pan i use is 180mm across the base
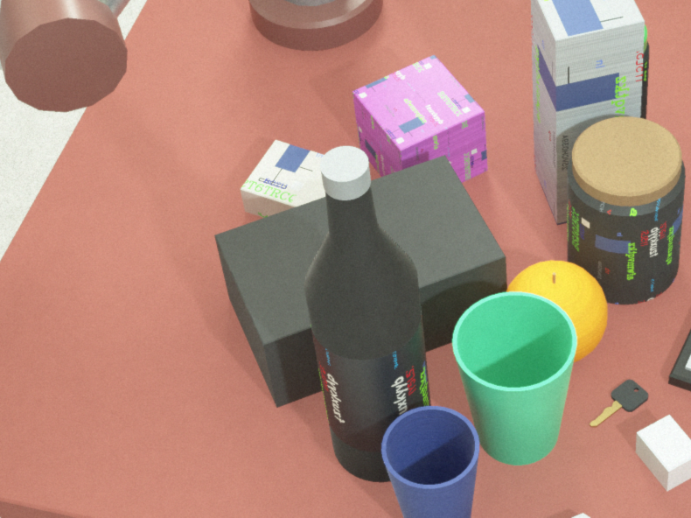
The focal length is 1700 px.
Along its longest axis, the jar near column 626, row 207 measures 150mm.
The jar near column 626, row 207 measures 86mm across.
